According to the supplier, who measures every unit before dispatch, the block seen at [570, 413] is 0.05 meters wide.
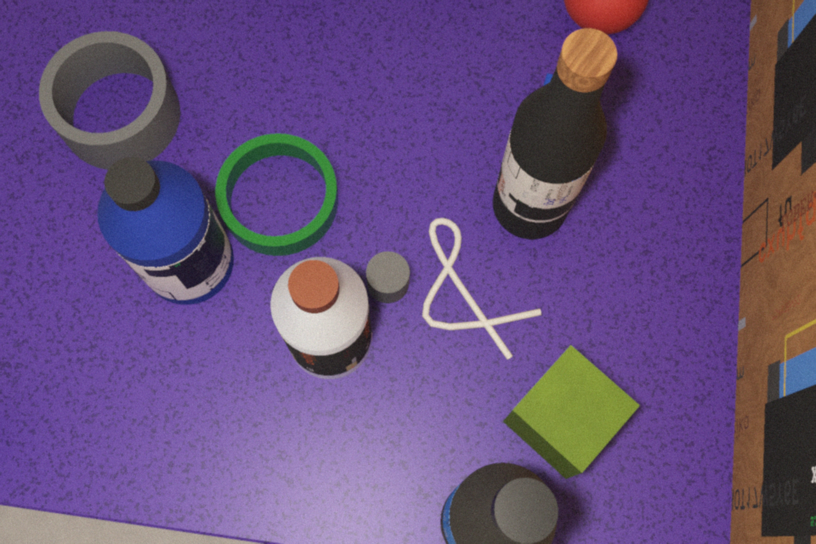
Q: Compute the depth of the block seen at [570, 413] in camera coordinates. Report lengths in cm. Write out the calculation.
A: Actual size ≈ 5.0 cm, as given
Endpoints: (535, 383), (605, 444)
Size in pixels = √((605 - 535)² + (444 - 383)²) = 93 px
Focal length ≈ 920 px
Depth = focal length · actual size / size in pixels = 920 · 5.0 / 93 = 49.5 cm
